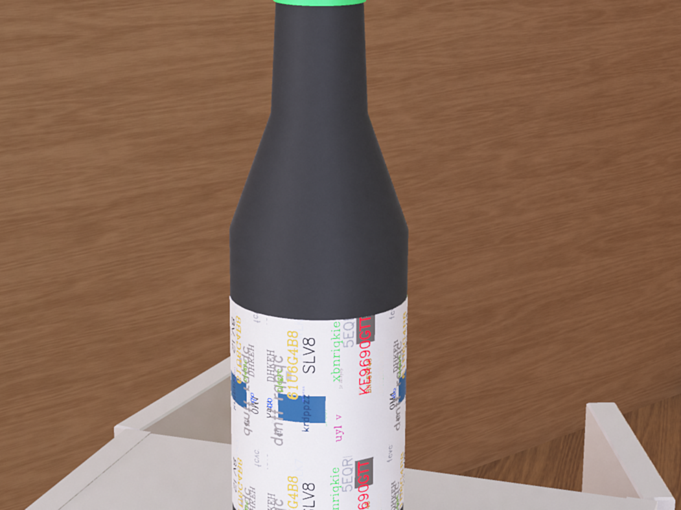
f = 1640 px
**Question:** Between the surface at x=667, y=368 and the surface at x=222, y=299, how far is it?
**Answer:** 1601 millimeters

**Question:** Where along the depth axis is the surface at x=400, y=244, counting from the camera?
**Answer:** 536 millimeters

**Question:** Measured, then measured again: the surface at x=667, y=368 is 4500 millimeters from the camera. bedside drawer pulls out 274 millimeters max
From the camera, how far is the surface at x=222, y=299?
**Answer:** 3401 millimeters

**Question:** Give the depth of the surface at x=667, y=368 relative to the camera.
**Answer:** 4500 millimeters

